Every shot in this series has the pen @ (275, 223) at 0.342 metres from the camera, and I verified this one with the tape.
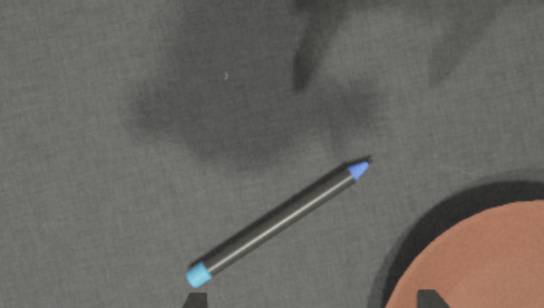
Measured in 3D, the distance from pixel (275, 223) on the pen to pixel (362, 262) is 0.064 metres.
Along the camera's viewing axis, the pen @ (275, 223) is 0.342 metres out.
